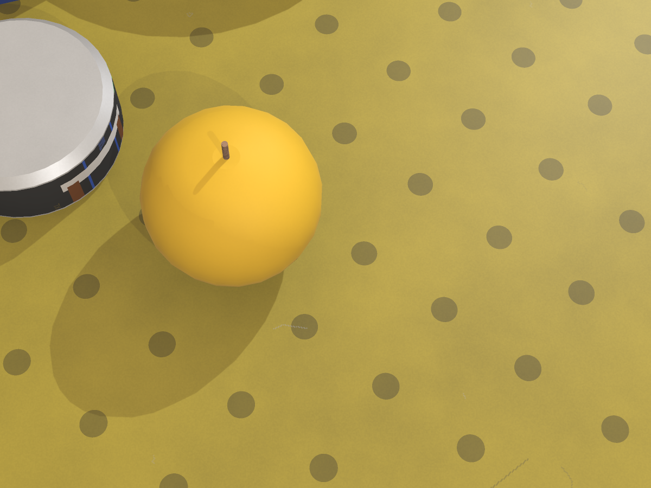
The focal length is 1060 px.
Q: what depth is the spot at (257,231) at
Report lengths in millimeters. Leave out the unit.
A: 403
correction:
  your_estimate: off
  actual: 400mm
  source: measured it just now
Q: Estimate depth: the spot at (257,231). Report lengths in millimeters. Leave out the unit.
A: 400
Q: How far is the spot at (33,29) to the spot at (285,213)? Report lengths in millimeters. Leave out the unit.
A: 148
